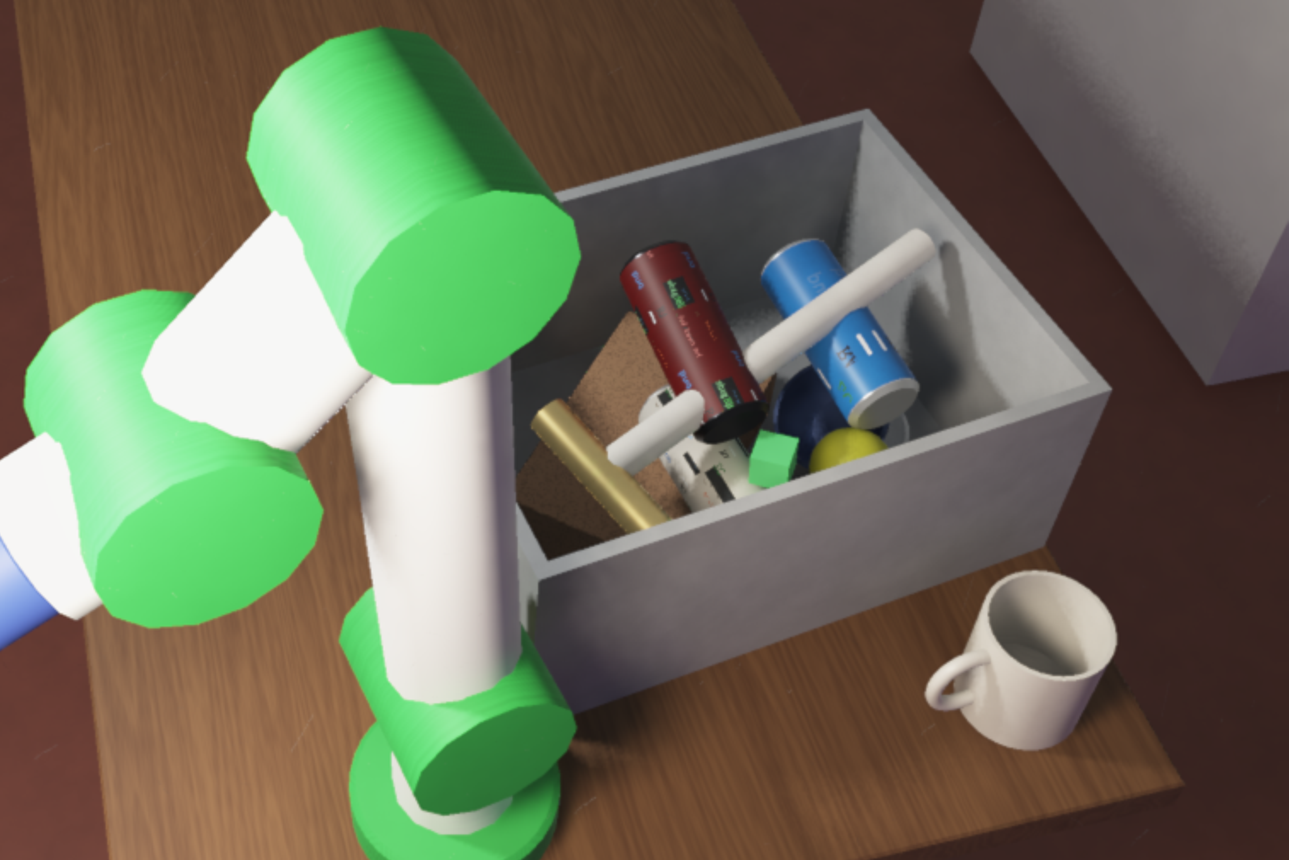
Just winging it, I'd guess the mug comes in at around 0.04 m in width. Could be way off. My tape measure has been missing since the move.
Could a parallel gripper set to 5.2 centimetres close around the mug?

no

